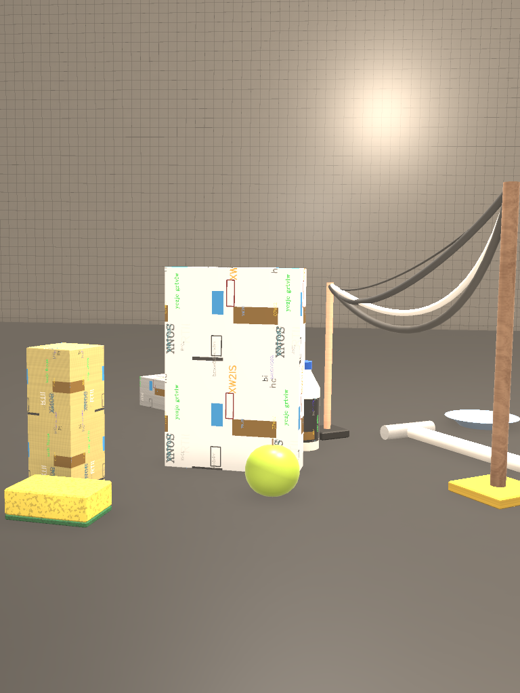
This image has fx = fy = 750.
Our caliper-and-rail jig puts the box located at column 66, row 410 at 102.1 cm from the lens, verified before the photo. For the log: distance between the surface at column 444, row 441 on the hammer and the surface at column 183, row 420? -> 49 cm
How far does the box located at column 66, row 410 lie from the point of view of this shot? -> 102.1 cm
